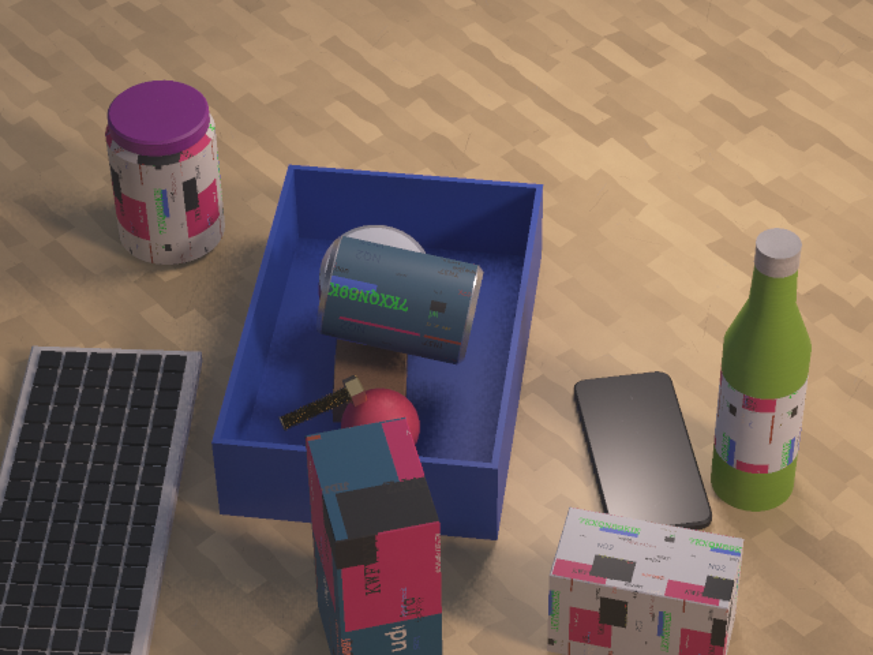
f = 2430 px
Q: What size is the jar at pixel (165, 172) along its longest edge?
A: 0.15 m, roughly.
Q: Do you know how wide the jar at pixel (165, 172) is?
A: About 0.08 m across.
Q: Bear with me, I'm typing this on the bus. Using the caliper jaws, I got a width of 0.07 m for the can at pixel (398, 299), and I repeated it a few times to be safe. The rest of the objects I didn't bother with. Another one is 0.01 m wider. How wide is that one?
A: That comes to 0.08 m.
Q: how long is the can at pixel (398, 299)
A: 0.11 m end to end.
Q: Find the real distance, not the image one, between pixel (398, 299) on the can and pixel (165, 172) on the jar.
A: It comes to 0.23 m.
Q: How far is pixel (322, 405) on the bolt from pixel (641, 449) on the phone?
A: It comes to 0.23 m.
